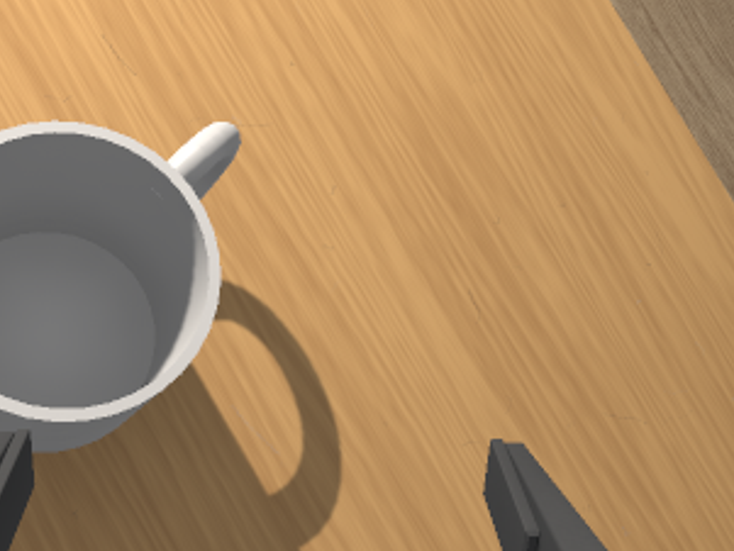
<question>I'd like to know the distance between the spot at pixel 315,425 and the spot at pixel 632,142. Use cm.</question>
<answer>19</answer>
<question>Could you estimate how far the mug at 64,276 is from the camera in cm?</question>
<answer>31.2</answer>
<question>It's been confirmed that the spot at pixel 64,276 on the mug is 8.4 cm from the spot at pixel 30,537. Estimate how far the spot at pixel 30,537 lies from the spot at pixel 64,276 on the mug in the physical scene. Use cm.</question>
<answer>8.4</answer>
